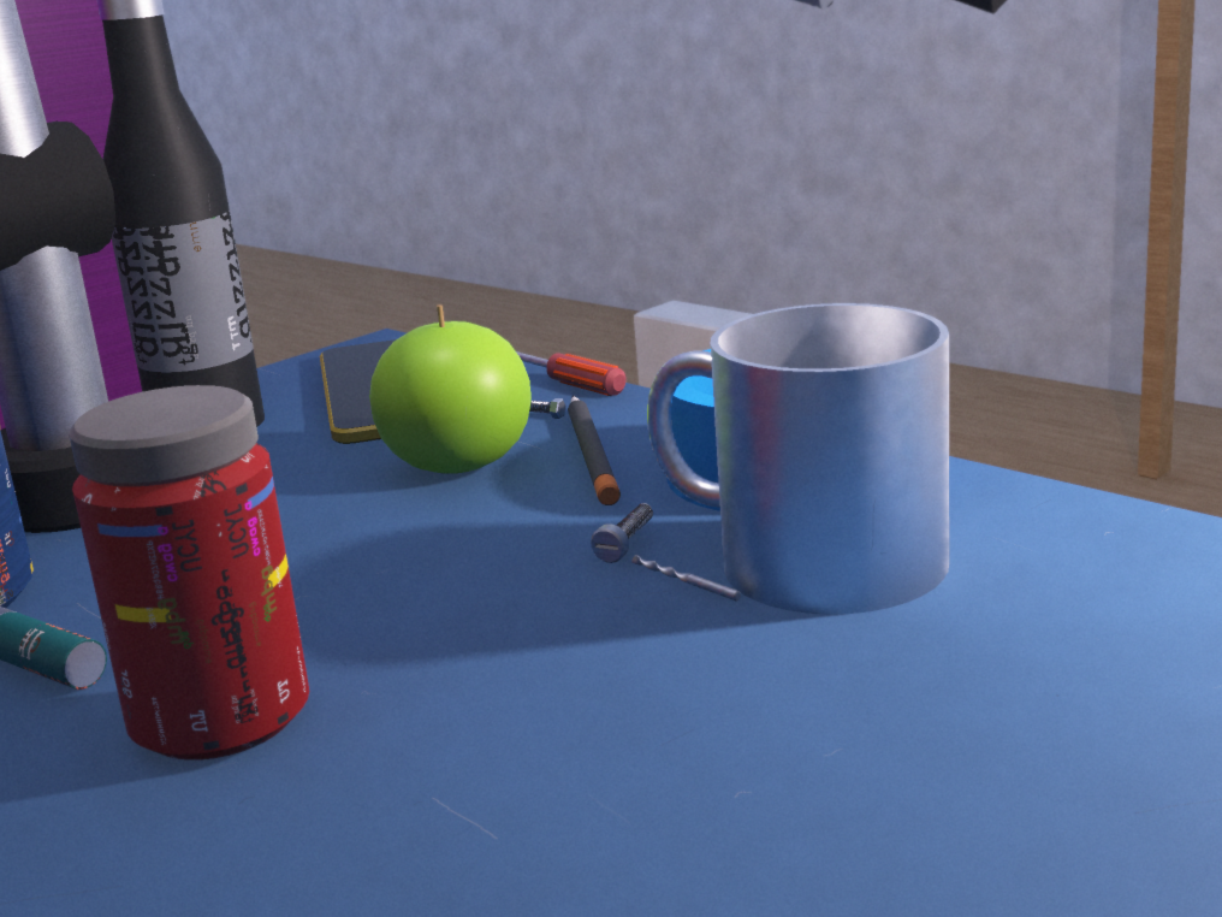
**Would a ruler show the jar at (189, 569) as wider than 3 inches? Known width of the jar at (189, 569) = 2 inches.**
No

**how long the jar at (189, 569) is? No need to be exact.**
4 inches

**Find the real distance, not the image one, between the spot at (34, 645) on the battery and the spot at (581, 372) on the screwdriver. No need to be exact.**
12 inches

